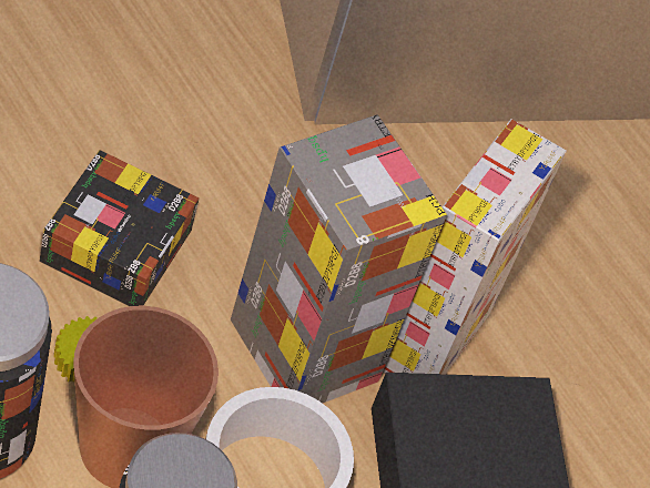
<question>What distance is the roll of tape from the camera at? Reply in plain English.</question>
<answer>In camera coordinates, the roll of tape has a depth of 1.29 m.</answer>
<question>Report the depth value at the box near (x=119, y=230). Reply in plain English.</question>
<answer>The range from the camera to the box near (x=119, y=230) is 1.35 m.</answer>
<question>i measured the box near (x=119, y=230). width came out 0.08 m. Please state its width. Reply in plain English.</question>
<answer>The width of the box near (x=119, y=230) is 0.08 m.</answer>
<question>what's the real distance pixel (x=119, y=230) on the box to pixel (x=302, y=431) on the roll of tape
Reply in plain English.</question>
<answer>The vector from pixel (x=119, y=230) on the box to pixel (x=302, y=431) on the roll of tape has a length of 0.18 m.</answer>
